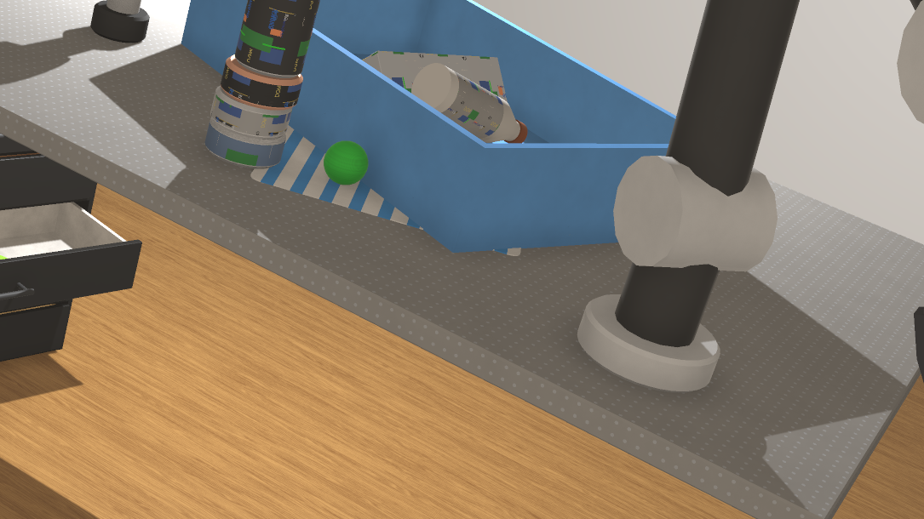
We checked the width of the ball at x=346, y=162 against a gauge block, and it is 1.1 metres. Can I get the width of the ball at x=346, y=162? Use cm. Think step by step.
1.1 metres can't be right, so I'll go by the picture.
Distance from the camera: about 159.8 cm
Opposite edges: (324, 162), (367, 162)
Size in the image = 367 - 324 = 43 px
Focal length: about 1470 px
Actual size = distance from the camera * size in the image / focal length = 159.8 * 43 / 1470 = 4.7 cm
